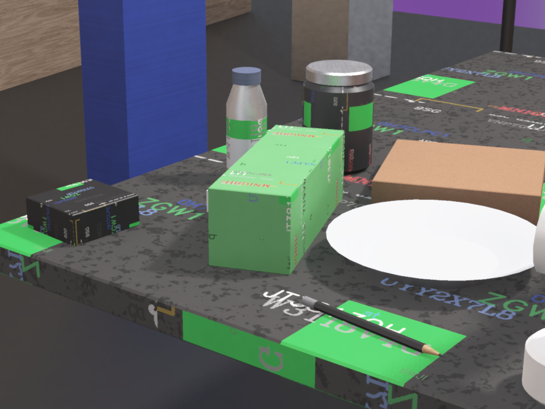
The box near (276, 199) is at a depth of 90 centimeters.
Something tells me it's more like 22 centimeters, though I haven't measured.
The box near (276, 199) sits 90 centimeters from the camera.
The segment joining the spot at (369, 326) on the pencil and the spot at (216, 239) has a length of 18 centimeters.
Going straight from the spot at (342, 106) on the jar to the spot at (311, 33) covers 322 centimeters.
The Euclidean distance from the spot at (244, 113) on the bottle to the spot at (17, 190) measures 211 centimeters.
